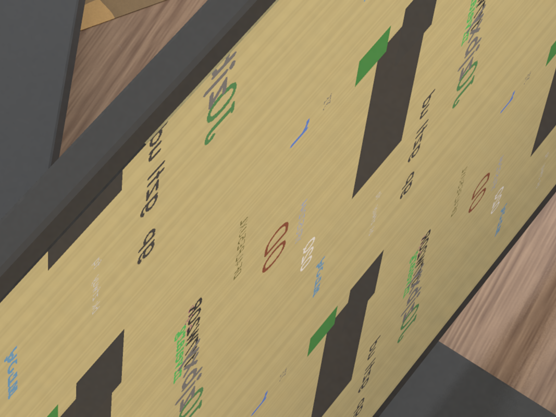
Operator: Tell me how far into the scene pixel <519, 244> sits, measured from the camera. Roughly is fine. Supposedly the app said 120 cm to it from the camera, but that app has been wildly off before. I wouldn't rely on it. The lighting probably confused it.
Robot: About 100 cm.
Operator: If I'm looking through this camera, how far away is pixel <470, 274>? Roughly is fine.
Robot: About 87 cm.
